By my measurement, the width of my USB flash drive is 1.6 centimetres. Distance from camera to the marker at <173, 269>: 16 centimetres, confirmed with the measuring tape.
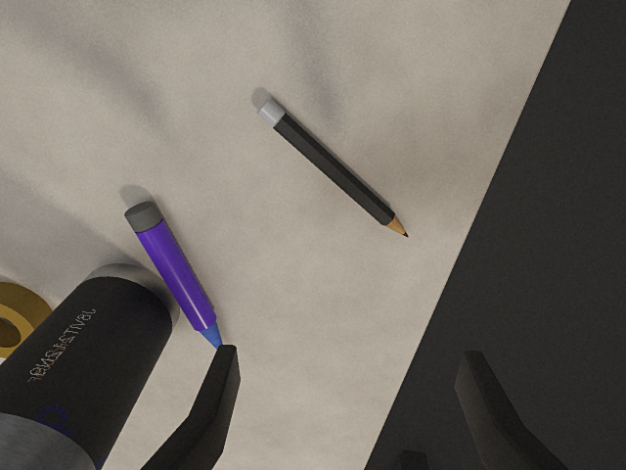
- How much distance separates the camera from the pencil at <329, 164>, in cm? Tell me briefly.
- 13.9 cm.
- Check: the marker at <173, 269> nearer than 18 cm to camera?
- Yes.
